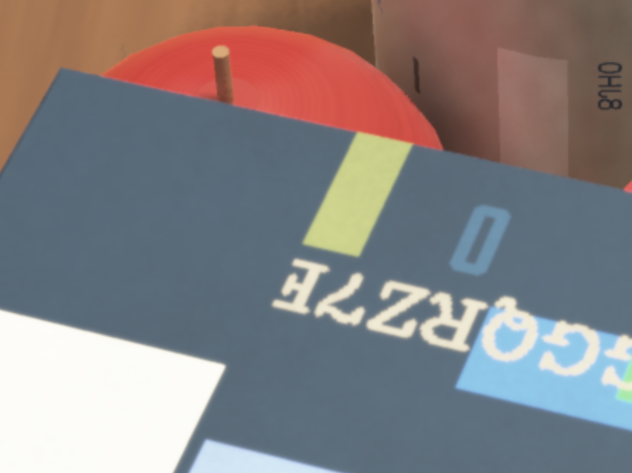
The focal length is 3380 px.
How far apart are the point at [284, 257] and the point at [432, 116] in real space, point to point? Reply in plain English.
Around 19.9 cm.
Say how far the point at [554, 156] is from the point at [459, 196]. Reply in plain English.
Somewhere around 18.4 cm.
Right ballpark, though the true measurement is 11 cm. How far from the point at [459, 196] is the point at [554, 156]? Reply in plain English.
Straight line: 11 cm.
